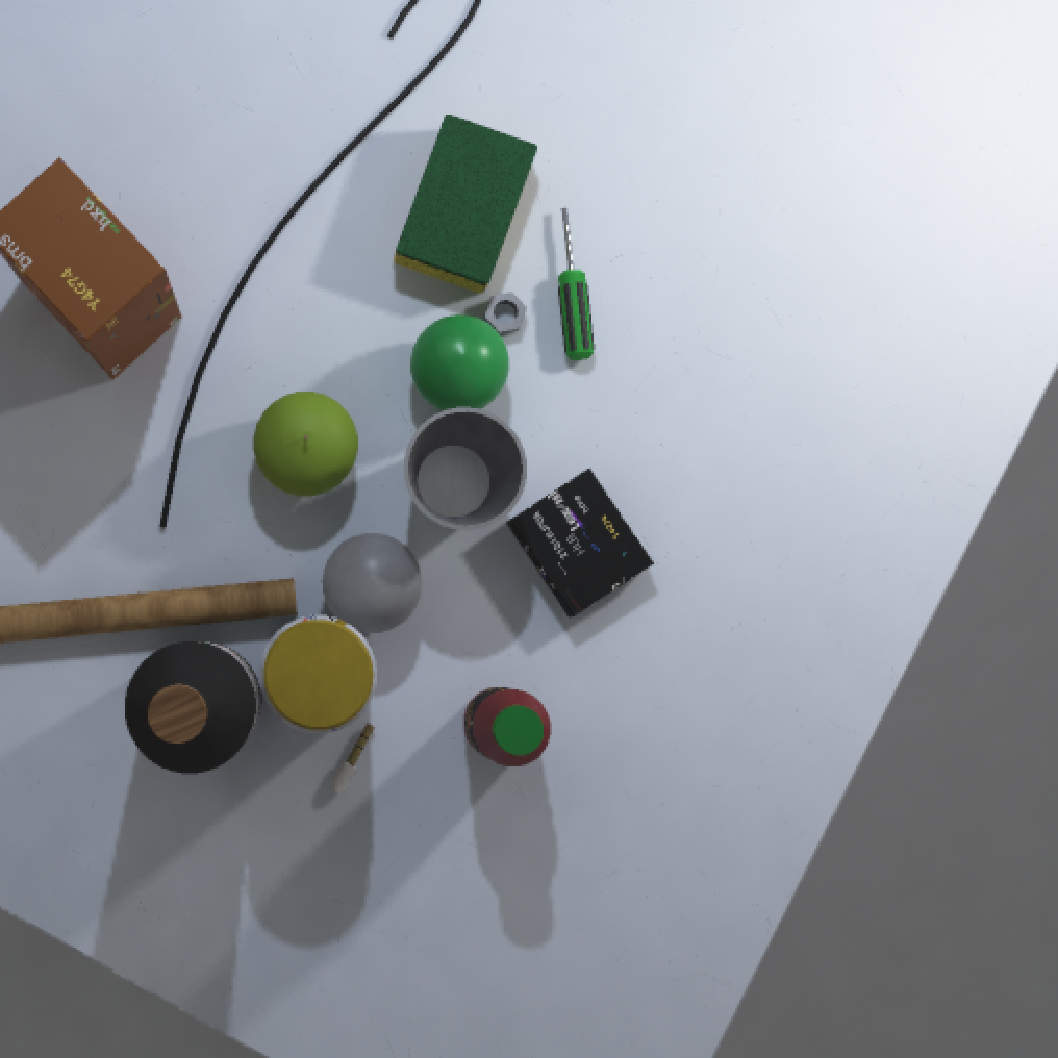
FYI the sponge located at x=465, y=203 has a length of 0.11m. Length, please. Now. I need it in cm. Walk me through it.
True span ~ 11.0 cm (given)
Answer: 11.0 cm
